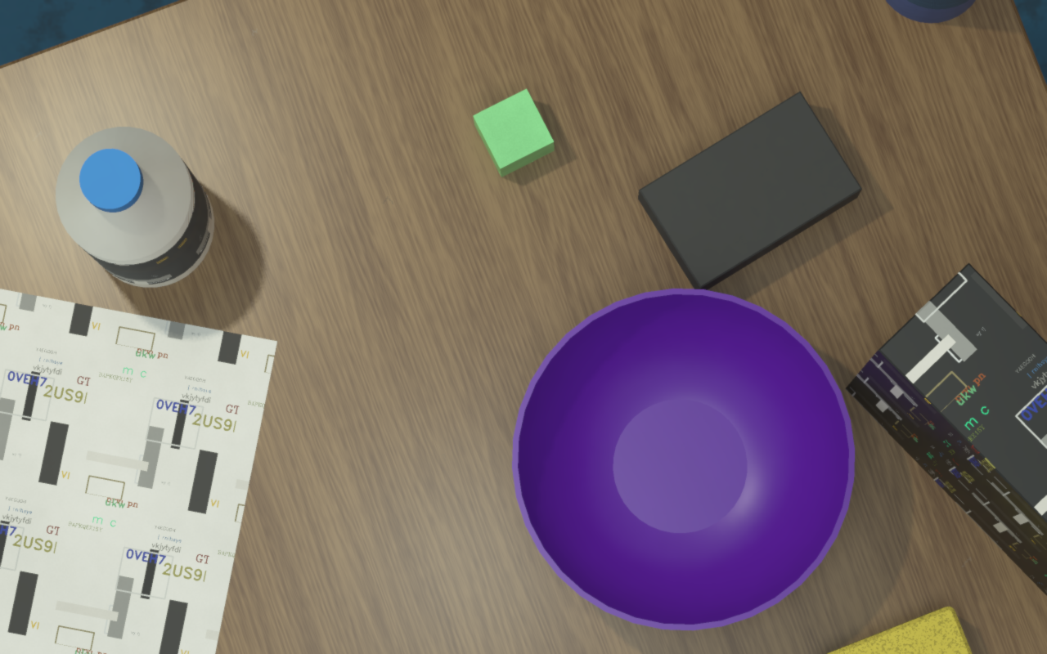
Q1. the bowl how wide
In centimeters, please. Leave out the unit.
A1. 18

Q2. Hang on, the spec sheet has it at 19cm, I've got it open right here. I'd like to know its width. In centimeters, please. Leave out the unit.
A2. 19

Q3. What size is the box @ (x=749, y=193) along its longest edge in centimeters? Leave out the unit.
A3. 11

